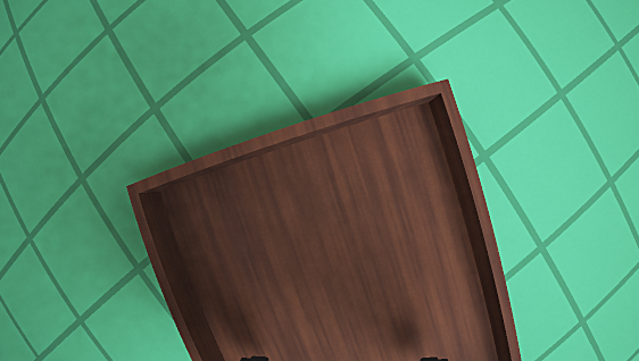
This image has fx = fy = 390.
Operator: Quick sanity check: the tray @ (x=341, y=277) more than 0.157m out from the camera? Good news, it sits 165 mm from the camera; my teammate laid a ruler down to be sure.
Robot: Yes
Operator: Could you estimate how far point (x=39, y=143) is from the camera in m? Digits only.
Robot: 0.174
